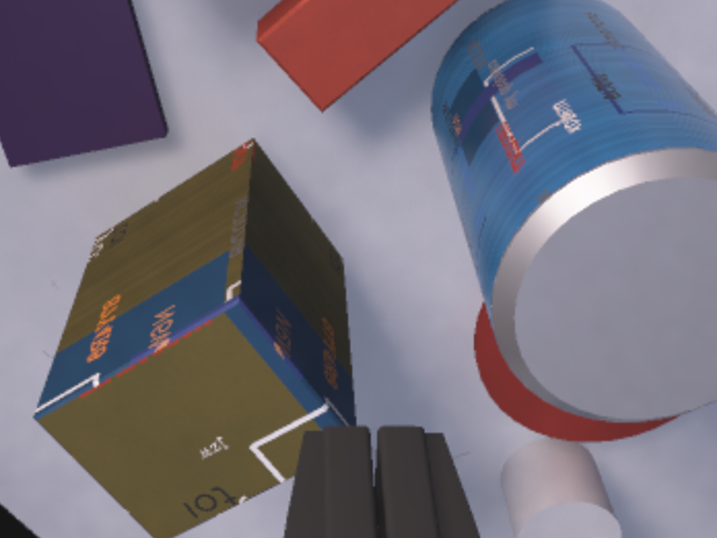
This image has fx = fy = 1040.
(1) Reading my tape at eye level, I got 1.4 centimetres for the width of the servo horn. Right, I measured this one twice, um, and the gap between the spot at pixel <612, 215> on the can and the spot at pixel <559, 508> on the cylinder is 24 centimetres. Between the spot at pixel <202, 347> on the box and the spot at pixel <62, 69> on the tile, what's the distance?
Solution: I get 14.5 centimetres.
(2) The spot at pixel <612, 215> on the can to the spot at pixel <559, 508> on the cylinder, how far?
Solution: It comes to 24 centimetres.
